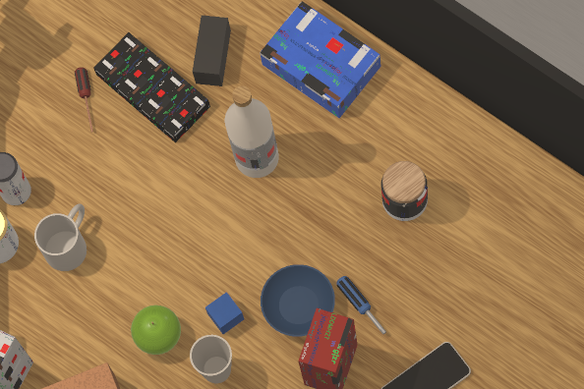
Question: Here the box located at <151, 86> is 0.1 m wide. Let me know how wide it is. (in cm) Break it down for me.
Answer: Real size = 10.0 cm (from the question)
No estimate is needed, so the answer is 10.0 cm.
